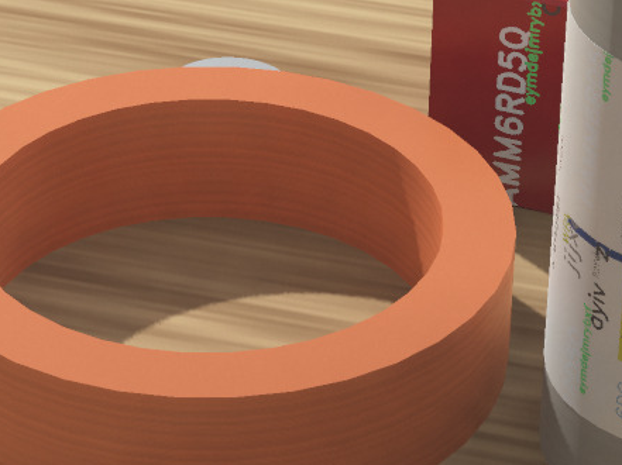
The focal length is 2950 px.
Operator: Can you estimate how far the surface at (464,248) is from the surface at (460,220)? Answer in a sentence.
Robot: The Euclidean distance from the surface at (460,220) to the surface at (464,248) measures 0.8 centimetres.
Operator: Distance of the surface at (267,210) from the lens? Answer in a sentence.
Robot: The camera is separated from the surface at (267,210) by 51.8 centimetres.
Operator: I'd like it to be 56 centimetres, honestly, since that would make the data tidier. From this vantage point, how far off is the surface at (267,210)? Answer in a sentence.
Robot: Along the camera's viewing axis, the surface at (267,210) is 51.8 centimetres out.
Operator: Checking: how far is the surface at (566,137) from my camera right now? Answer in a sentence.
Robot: The camera sees the surface at (566,137) at a depth of 43 centimetres.
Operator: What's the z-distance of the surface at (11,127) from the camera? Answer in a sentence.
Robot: Measured from the camera, the surface at (11,127) is 49.8 centimetres away.
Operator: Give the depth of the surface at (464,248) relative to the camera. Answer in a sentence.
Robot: The distance from the camera to the surface at (464,248) is 46.8 centimetres.
